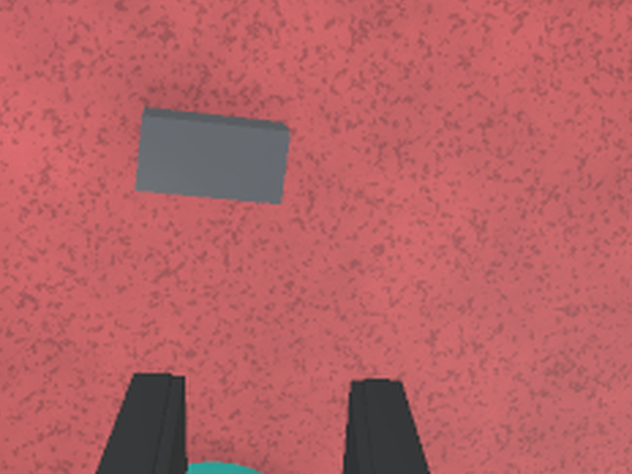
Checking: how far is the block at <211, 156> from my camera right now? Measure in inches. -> ~13 inches
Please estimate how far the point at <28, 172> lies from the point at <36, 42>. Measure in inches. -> ~2.2 inches
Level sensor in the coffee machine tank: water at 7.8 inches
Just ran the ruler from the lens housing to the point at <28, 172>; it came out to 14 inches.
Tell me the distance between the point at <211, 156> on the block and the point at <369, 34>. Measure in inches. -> ~3.6 inches
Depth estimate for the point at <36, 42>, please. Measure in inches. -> ~13.4 inches
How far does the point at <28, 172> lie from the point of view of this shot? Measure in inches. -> 14 inches
